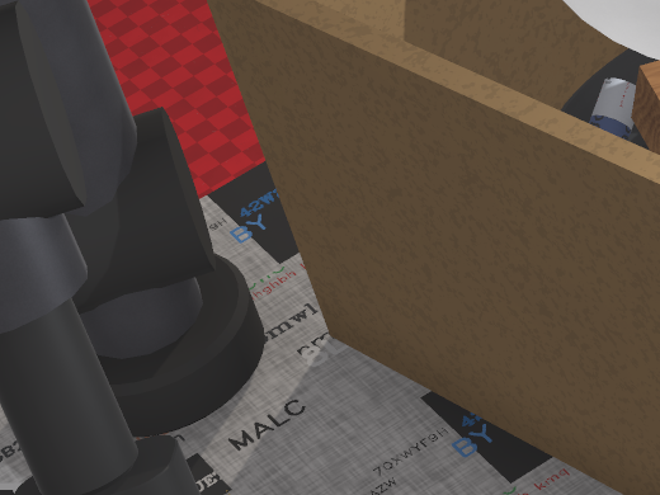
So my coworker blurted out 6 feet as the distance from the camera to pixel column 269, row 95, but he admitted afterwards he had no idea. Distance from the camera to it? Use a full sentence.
Relative to the camera, pixel column 269, row 95 sits at a depth of 5.2 feet.
